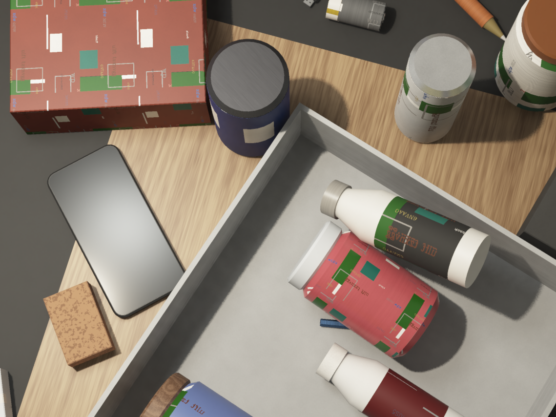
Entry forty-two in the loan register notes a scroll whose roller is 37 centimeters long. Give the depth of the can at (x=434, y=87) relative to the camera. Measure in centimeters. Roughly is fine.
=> 88
